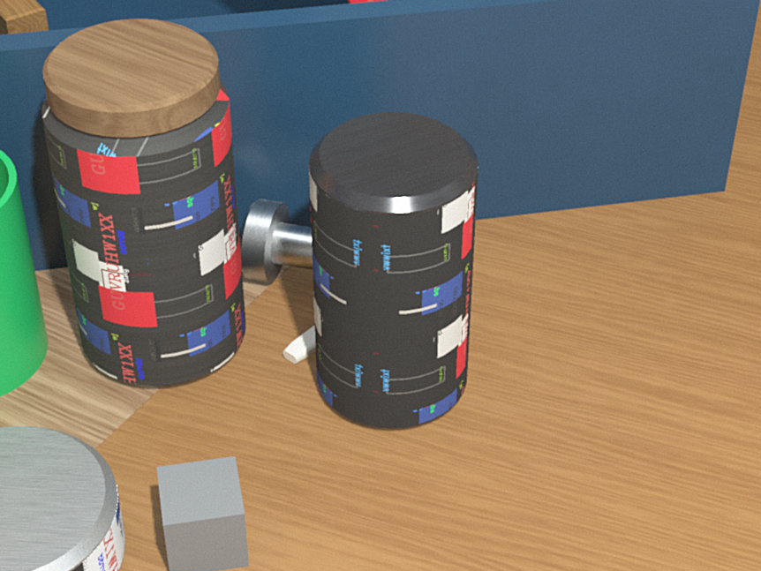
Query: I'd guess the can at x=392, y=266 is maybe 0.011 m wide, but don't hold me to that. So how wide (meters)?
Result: 0.064 m
